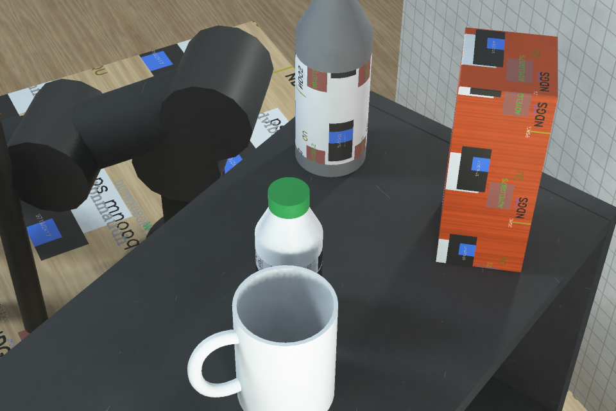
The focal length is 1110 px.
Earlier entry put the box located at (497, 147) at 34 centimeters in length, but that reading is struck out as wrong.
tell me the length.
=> around 19.9 centimeters
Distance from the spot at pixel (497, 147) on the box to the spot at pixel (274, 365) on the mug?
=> Around 23.8 centimeters, point to point.
